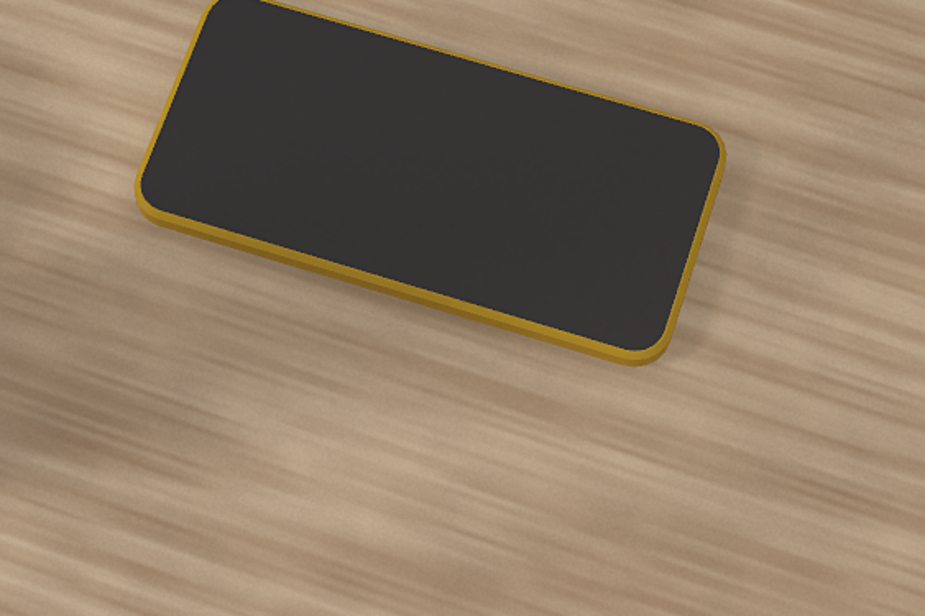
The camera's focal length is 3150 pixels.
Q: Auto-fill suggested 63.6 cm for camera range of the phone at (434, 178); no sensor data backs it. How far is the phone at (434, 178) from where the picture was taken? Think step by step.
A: True span: about 15.5 cm
Edge pixels: (170, 96), (697, 254)
Span in pixels = sqrt((697 - 170)^2 + (254 - 96)^2) = 550 px
Depth = focal length * true span / span in pixels = 3150 * 15.5 / 550 = 88.8 cm
